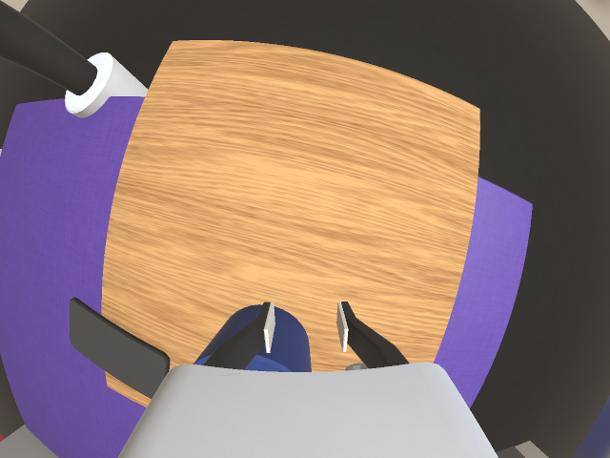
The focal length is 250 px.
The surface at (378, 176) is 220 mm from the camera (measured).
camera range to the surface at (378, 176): 220 mm
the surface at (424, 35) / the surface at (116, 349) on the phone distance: 1455 mm
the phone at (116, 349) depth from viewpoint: 206 mm
